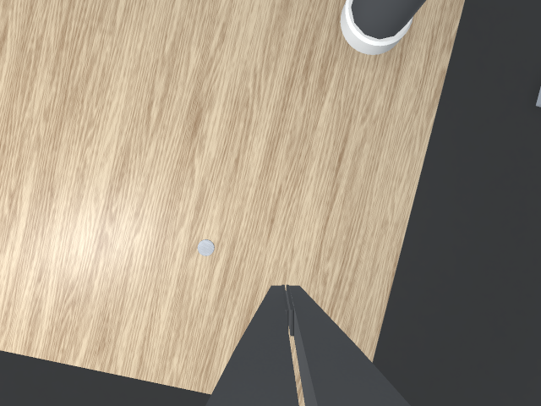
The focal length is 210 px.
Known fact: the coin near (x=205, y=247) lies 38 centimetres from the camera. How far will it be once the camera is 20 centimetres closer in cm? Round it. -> Going by the figure you gave, it's 18 centimetres.
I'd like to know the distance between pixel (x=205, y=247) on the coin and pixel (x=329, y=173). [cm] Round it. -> Pixel (x=205, y=247) on the coin and pixel (x=329, y=173) are 27 centimetres apart.
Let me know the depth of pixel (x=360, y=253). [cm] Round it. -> The distance from the camera to pixel (x=360, y=253) is 39 centimetres.
